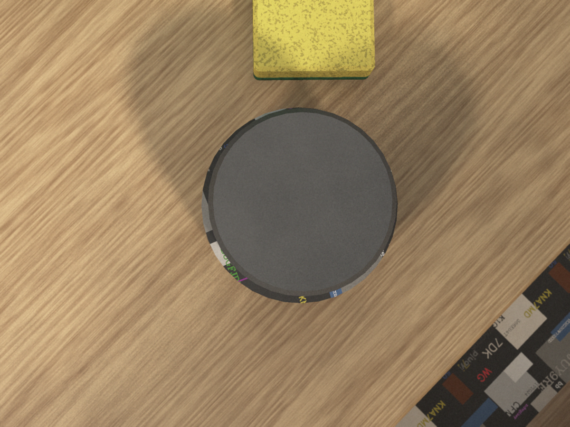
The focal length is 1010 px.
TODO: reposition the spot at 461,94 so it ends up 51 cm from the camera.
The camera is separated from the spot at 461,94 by 49 cm.
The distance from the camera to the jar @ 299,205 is 39 cm.
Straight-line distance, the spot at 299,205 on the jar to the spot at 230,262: 3 cm.
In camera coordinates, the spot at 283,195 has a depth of 39 cm.
